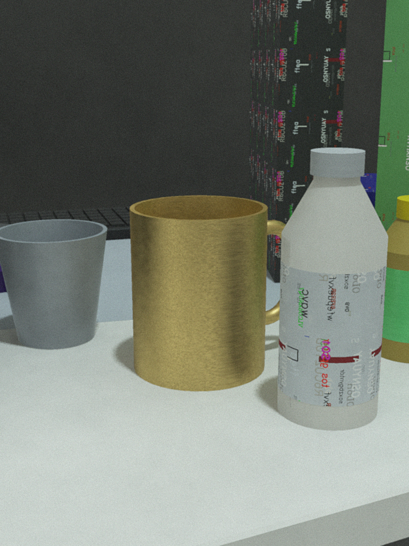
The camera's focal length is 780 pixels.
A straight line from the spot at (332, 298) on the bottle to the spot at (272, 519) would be 4.9 inches long.
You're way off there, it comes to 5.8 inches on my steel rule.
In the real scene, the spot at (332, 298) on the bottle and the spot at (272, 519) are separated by 5.8 inches, point to point.
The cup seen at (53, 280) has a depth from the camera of 25.4 inches.
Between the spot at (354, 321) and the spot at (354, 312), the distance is 0.2 inches.
